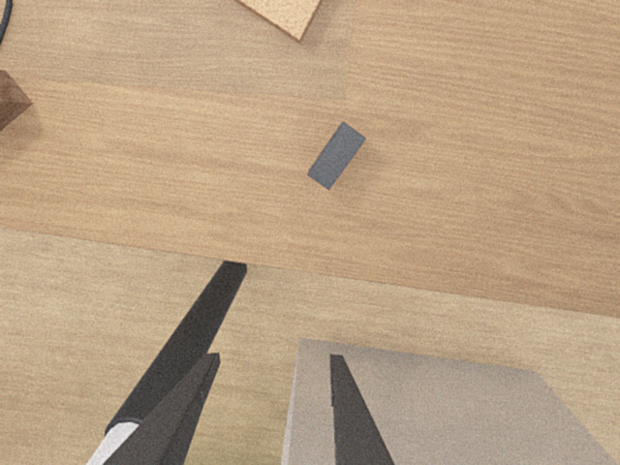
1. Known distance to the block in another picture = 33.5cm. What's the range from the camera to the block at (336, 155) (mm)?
358 millimeters
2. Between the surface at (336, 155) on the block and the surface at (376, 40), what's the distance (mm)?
133 millimeters
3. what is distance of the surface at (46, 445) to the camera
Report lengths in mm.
1432 millimeters
